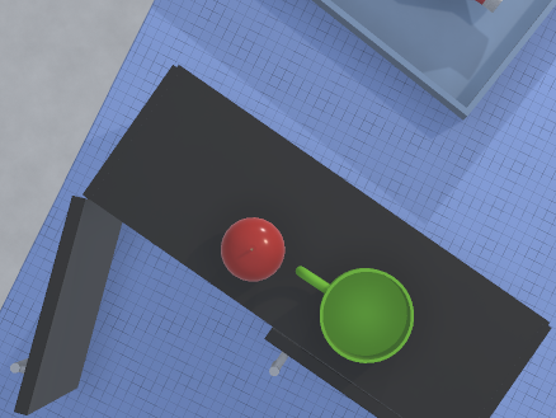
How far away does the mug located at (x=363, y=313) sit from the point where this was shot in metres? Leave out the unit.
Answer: 2.09
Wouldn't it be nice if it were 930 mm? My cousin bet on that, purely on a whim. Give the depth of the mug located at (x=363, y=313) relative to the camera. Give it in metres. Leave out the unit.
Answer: 2.09
